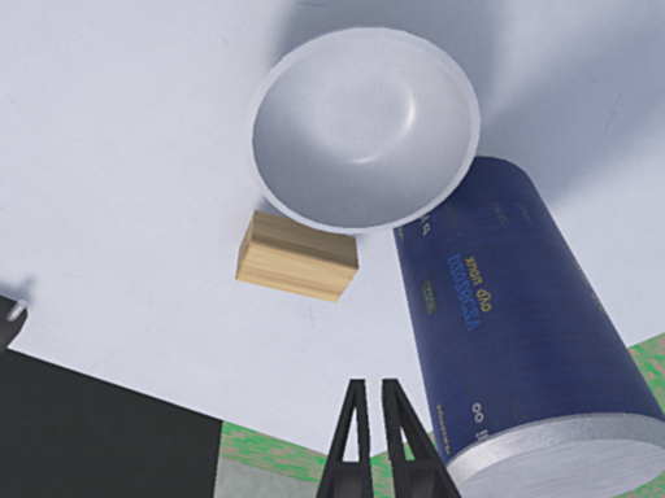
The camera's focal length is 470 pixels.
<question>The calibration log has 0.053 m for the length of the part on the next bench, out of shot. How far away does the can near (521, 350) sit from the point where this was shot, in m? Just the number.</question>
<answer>0.132</answer>
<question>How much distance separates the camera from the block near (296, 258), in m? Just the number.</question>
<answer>0.209</answer>
